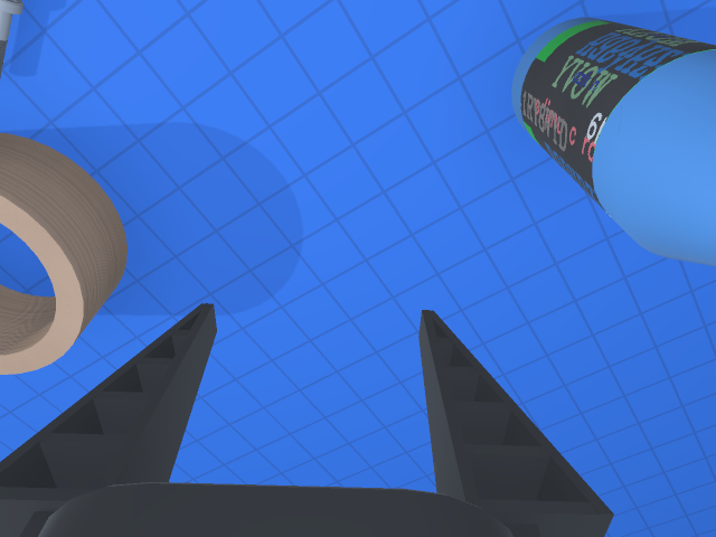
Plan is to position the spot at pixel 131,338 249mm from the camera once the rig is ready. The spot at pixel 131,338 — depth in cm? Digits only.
28.9

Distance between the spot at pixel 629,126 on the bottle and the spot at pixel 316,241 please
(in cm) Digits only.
15.8

